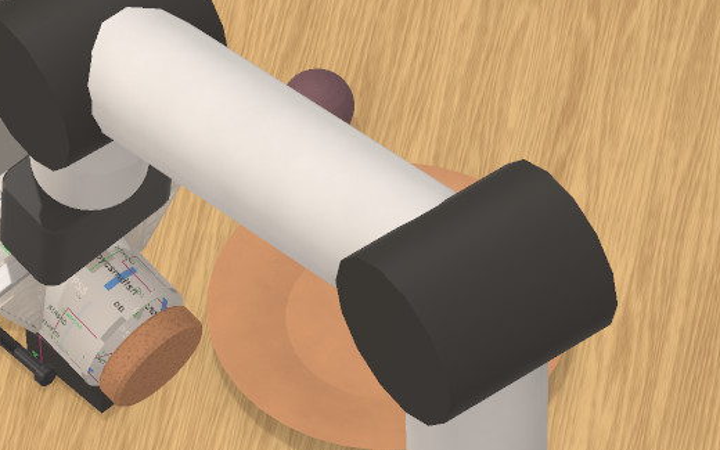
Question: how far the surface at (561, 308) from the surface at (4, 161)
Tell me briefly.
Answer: 0.77 m

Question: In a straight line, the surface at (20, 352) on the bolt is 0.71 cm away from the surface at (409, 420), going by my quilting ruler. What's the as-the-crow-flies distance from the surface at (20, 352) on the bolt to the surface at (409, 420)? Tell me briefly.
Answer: 0.71 cm can't be right. It looks like about 0.71 m.

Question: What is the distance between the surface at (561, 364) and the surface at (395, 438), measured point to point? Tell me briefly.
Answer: approx 0.11 m

